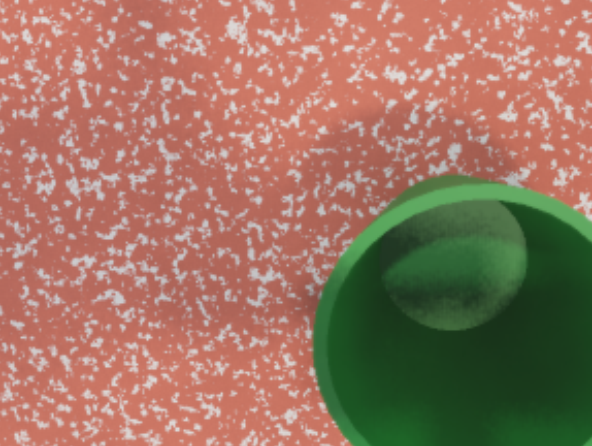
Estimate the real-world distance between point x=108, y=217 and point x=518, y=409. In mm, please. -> ~128 mm.
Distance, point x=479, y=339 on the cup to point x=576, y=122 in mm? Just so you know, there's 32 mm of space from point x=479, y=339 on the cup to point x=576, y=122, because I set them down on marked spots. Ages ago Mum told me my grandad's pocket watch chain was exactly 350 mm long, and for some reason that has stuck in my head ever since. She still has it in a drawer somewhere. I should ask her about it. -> 32 mm.
